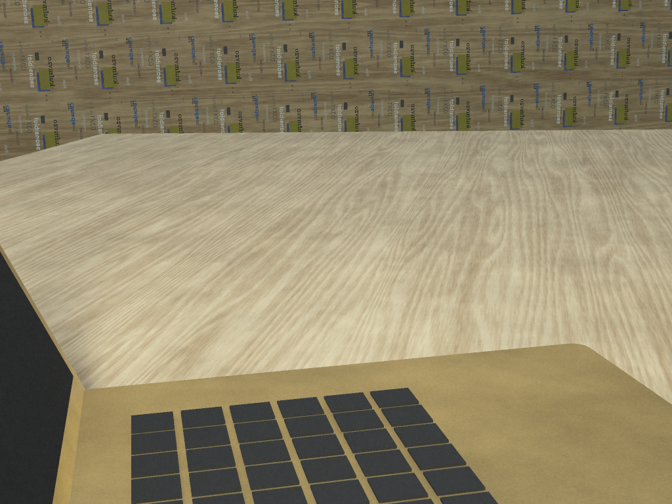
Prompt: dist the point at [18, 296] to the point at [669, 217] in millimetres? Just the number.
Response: 566

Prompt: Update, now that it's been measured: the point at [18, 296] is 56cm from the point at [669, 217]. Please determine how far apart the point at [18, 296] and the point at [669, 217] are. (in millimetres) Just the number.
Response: 560

